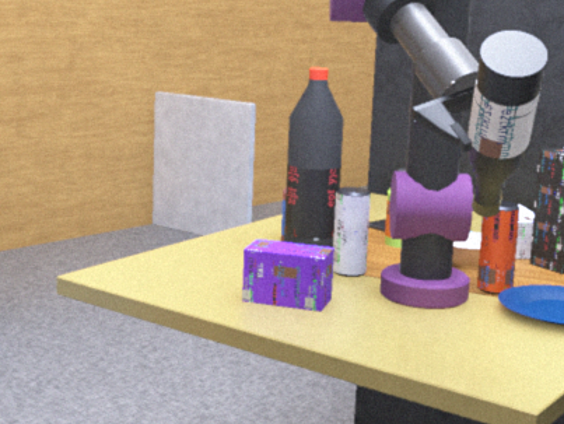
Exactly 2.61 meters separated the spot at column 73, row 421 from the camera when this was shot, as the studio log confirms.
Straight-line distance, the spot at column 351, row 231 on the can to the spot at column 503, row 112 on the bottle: 0.65 meters.
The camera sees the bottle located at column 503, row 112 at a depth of 1 meter.
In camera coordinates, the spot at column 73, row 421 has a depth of 2.61 meters.
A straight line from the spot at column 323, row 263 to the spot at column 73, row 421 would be 1.35 meters long.
